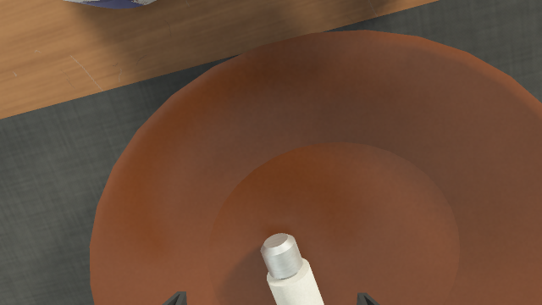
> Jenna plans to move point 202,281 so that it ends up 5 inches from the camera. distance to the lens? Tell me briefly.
6.2 inches or so.
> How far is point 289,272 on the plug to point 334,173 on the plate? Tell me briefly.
I get 1.6 inches.
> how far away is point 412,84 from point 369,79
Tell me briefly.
Around 0.5 inches, point to point.
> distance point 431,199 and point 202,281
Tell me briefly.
Estimated: 3.8 inches.
